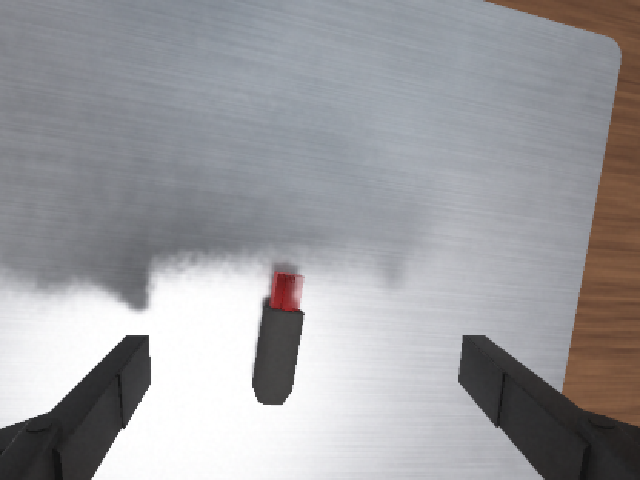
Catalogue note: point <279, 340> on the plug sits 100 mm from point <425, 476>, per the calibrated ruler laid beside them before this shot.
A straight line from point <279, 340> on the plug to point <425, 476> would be 100 mm long.
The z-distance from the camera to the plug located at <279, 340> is 170 mm.
